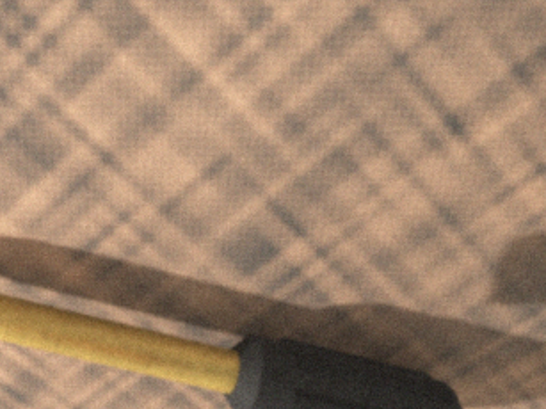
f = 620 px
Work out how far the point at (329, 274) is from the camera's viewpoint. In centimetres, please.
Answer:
The camera is 13.2cm from the point at (329, 274).
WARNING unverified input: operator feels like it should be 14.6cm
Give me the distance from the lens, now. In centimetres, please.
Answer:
13.2cm, roughly.
